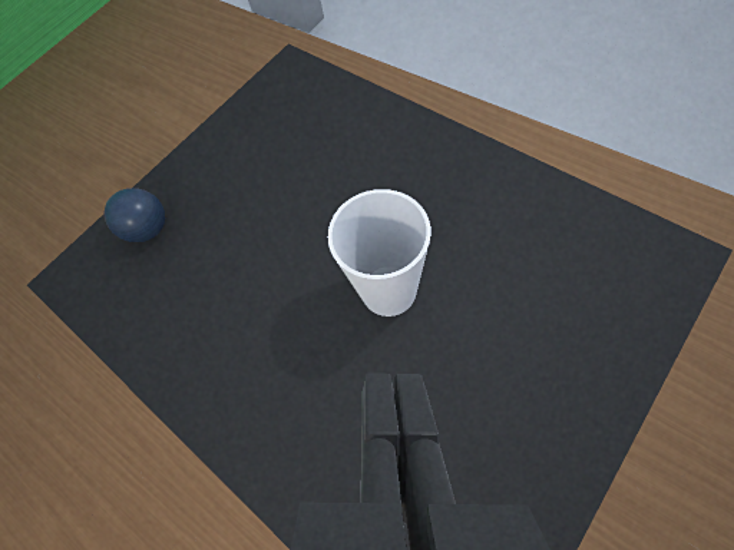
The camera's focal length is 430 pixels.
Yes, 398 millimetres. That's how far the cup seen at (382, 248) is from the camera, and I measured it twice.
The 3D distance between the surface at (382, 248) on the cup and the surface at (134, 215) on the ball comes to 250 millimetres.
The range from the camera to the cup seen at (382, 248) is 398 millimetres.
